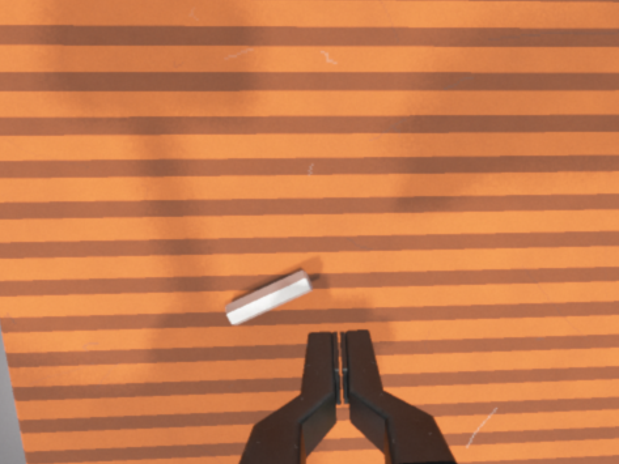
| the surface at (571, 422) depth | 8.7 inches |
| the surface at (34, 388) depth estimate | 8.4 inches |
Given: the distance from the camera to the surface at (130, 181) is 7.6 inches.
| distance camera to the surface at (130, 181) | 7.6 inches |
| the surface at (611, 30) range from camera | 7.2 inches |
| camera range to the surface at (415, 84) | 7.3 inches |
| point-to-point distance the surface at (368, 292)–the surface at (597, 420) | 4.8 inches |
